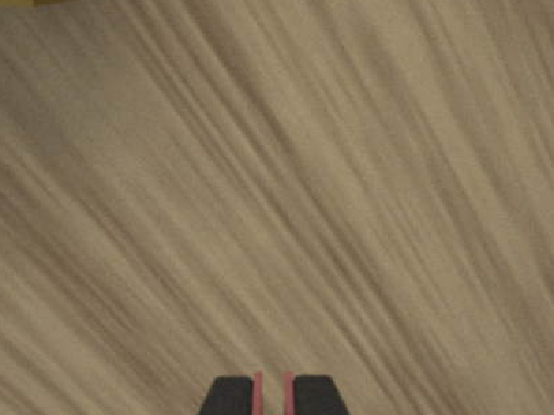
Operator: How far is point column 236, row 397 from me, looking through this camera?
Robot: I'd say 7.6 centimetres.
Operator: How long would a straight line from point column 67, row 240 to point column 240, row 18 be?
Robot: Somewhere around 11.1 centimetres.
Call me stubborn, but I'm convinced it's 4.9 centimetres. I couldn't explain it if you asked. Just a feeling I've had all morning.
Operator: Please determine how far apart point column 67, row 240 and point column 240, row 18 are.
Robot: Roughly 11.1 centimetres.
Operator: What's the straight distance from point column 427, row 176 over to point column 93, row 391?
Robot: That's roughly 17.8 centimetres.
